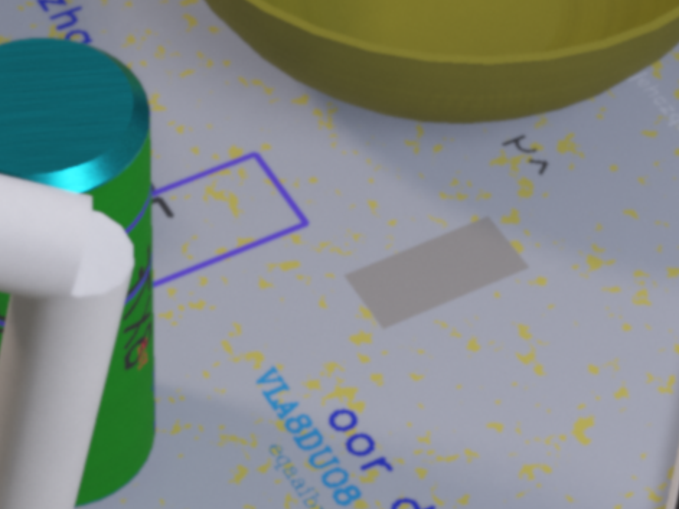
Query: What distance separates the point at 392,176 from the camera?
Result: Depth: 0.732 m.
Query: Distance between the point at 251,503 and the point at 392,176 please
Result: Close to 0.128 m.
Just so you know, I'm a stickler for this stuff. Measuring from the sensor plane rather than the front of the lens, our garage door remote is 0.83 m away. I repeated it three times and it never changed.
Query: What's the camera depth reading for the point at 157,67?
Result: 0.757 m or so.
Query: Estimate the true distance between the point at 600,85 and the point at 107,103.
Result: Close to 0.188 m.
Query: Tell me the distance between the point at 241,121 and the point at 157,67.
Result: Around 0.036 m.
